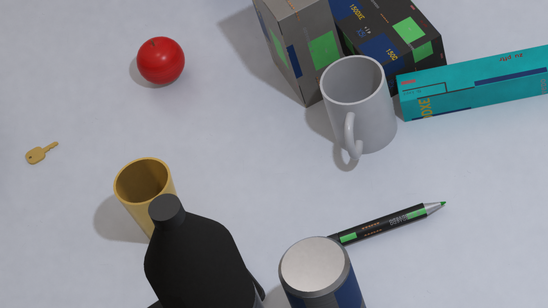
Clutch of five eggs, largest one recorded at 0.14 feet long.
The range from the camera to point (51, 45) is 5.9 feet.
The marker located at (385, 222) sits 4.8 feet from the camera.
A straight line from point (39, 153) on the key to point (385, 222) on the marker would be 1.6 feet long.
